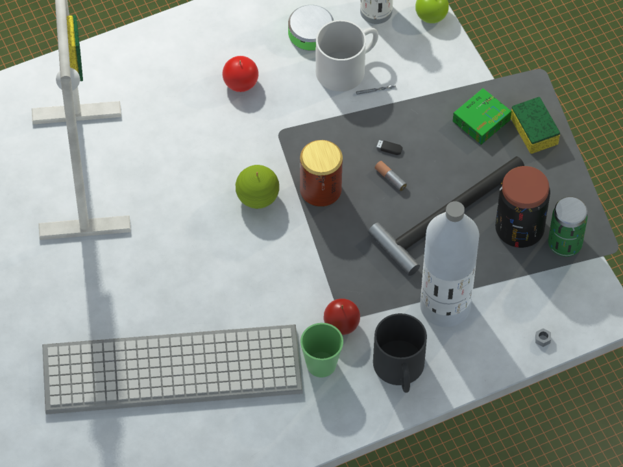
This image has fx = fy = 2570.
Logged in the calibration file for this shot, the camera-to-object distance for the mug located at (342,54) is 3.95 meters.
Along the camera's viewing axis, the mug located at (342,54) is 3.95 meters out.
